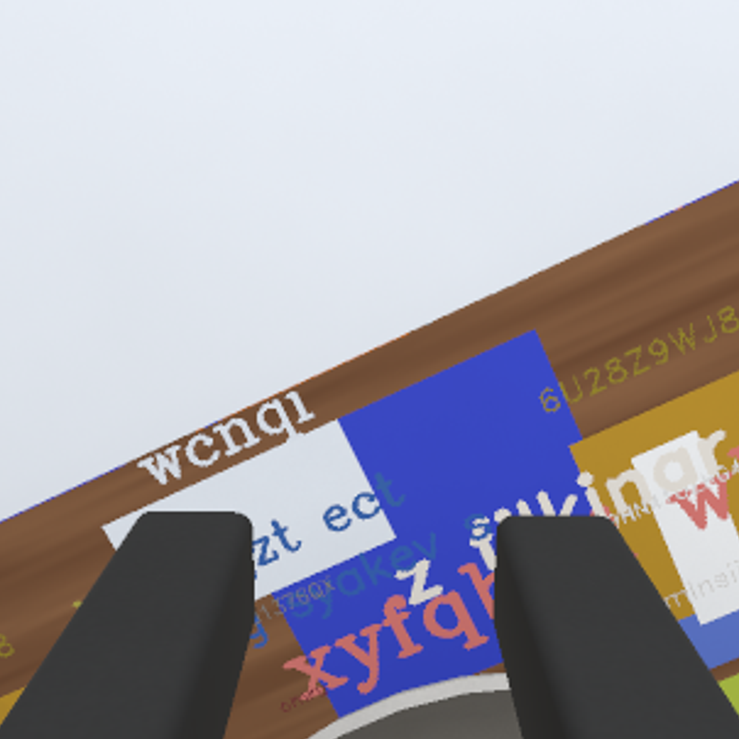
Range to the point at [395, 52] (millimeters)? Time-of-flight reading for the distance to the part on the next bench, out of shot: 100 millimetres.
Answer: 162 millimetres
